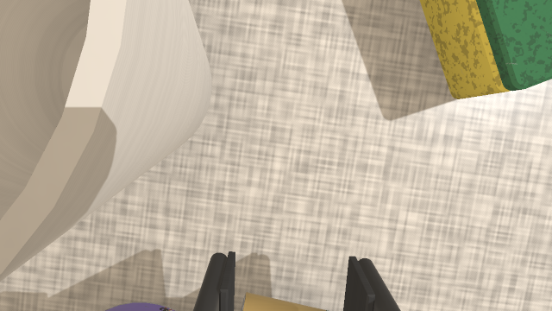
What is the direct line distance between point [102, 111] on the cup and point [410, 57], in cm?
13.5 centimeters

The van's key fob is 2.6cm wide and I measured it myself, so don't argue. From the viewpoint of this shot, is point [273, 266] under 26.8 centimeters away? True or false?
true

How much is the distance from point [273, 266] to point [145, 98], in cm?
11.8 centimeters

